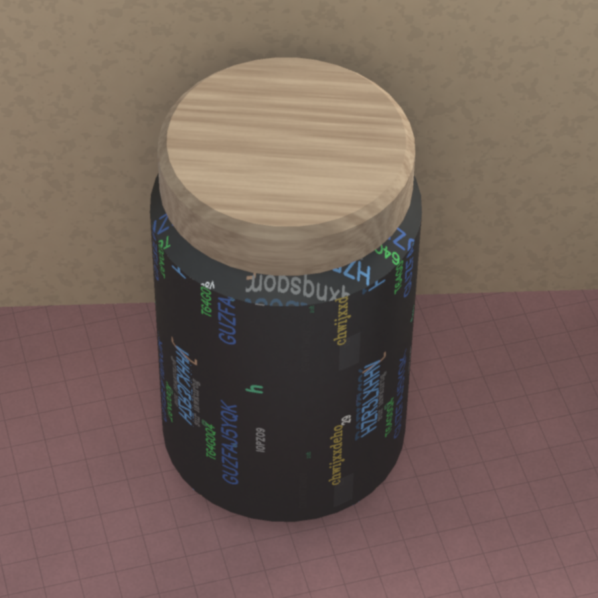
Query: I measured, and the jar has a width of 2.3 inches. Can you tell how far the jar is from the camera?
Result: ~18.5 inches
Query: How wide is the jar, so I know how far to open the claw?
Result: 2.3 inches
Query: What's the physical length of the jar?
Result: ~4.4 inches
